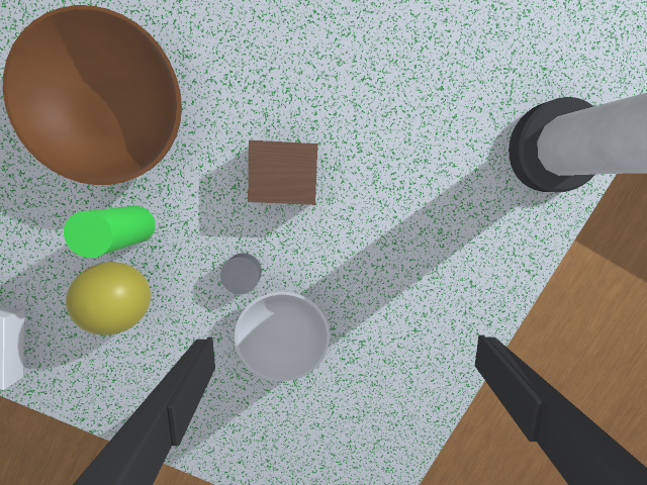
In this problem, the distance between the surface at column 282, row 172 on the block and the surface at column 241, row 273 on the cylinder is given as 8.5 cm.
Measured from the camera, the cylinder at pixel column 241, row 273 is 27.3 cm away.
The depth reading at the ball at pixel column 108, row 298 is 23.8 cm.
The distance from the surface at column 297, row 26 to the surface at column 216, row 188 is 13.8 cm.
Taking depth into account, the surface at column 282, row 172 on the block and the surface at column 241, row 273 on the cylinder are 8.5 cm apart.
